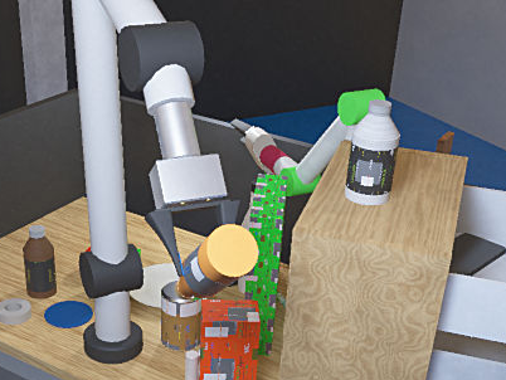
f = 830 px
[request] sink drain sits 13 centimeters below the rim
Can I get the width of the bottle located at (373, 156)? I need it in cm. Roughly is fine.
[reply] Looks like 6 centimeters.
